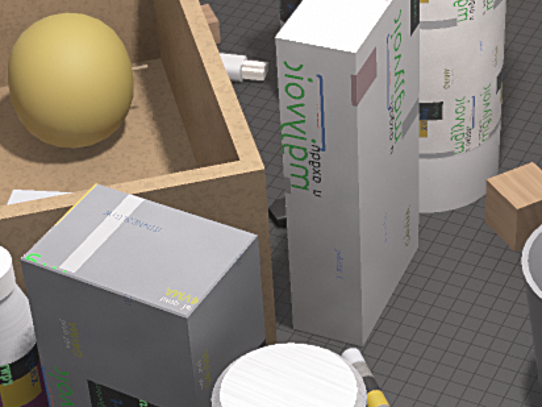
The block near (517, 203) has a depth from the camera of 0.928 m.
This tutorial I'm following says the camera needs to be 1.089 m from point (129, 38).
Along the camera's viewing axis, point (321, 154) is 0.818 m out.
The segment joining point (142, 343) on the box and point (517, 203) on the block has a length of 0.287 m.
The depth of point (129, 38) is 1.099 m.
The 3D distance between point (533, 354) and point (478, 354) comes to 0.029 m.
